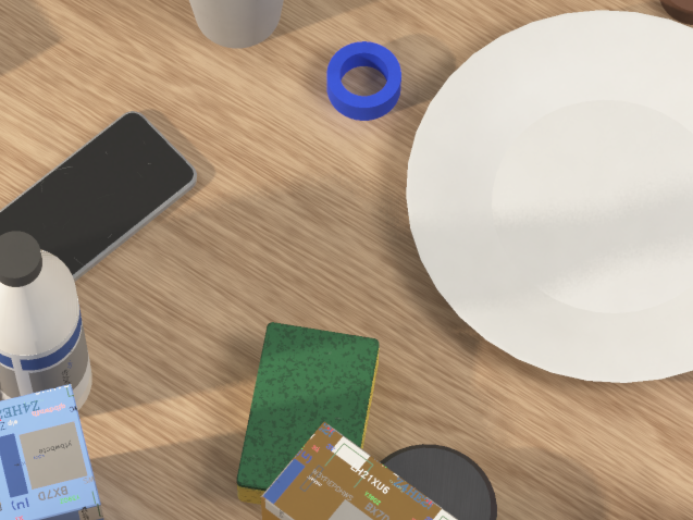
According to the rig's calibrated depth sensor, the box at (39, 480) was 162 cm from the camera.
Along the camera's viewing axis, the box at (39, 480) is 162 cm out.
